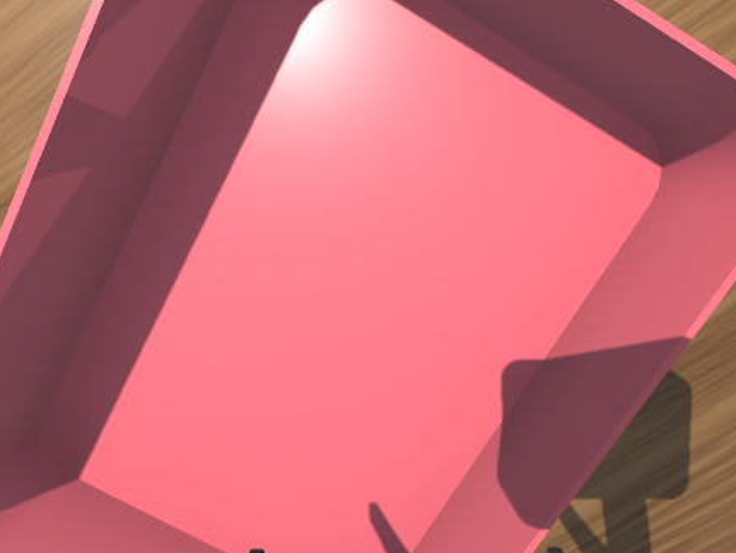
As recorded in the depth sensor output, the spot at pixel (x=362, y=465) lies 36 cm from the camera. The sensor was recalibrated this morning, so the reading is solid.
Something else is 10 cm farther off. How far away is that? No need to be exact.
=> 46 cm.
